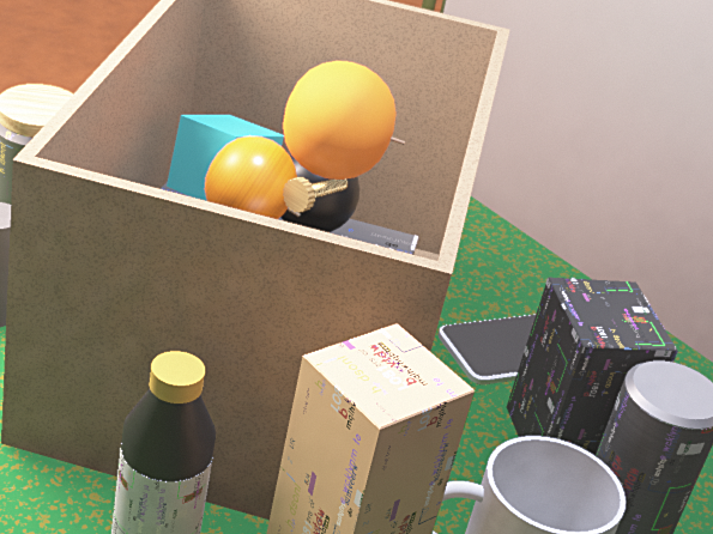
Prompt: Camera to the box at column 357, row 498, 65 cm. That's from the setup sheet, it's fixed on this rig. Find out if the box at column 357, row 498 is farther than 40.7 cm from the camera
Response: Yes

